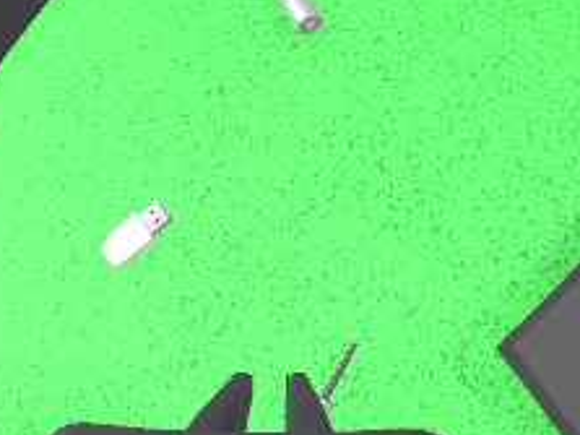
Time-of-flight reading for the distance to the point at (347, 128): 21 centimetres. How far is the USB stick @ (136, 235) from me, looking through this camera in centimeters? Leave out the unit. 20.1
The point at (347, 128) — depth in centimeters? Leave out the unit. 21
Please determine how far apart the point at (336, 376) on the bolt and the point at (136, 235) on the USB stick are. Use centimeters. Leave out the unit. 11
